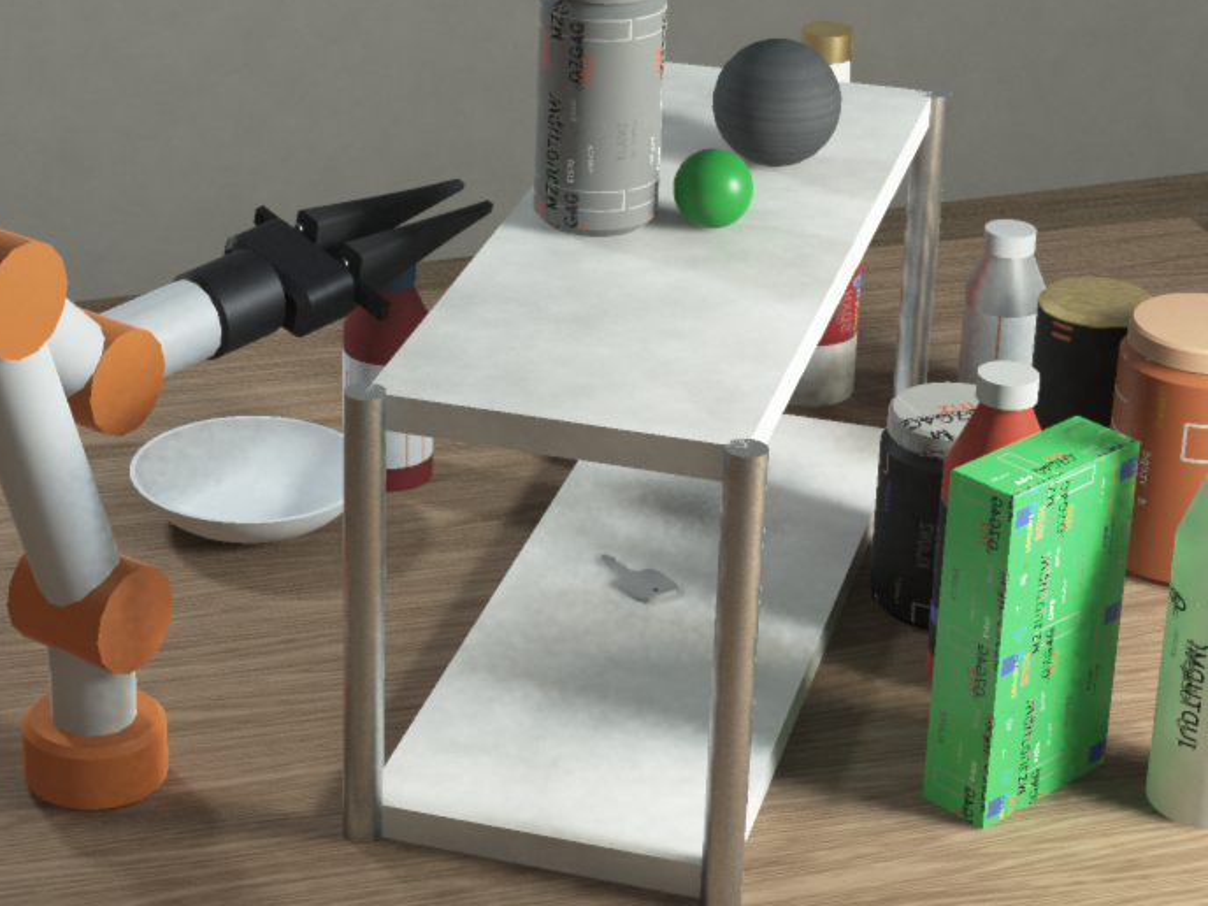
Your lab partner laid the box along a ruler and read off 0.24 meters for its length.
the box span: 0.24 meters
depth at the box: 1.87 meters
